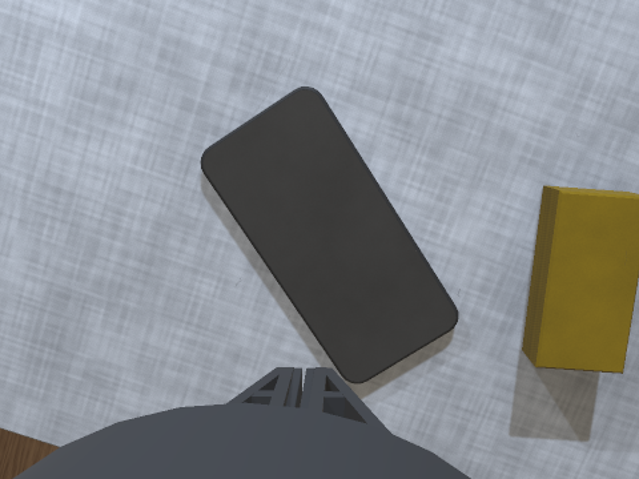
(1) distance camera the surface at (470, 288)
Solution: 349 millimetres
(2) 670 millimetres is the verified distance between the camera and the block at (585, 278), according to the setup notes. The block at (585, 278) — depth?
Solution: 670 millimetres
